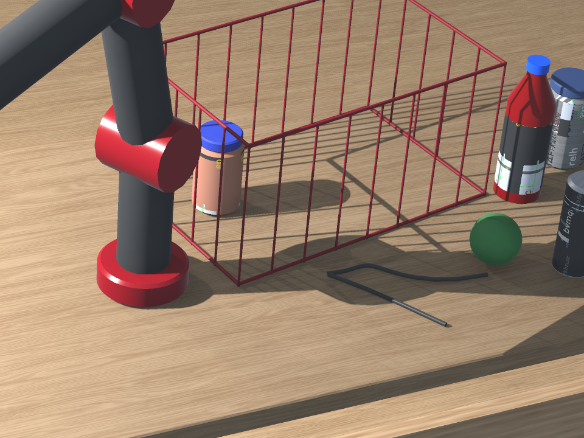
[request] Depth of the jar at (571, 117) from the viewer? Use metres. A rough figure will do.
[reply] The camera is 2.7 metres from the jar at (571, 117).
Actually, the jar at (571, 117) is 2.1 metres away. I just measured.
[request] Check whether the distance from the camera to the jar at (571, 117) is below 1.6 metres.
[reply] No.
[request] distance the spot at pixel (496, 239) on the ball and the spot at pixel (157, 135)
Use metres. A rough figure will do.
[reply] Straight line: 0.4 metres.
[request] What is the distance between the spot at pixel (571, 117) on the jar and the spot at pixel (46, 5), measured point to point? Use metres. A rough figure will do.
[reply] It comes to 0.7 metres.
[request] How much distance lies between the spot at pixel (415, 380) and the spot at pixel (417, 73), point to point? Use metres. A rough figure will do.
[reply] Straight line: 1.9 metres.
